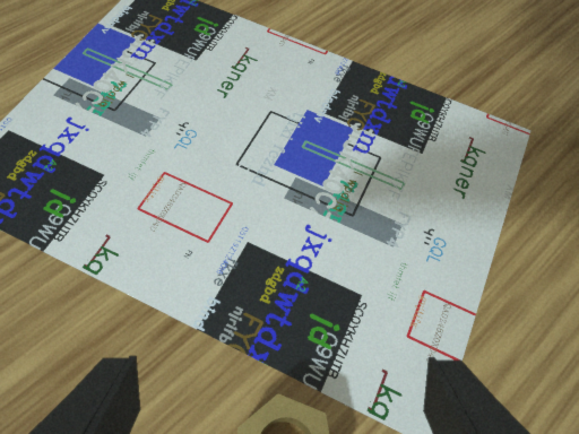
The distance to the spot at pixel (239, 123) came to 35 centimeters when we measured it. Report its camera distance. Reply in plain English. The depth is 35 centimeters.
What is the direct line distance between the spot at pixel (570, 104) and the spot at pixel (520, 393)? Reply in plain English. 23 centimeters
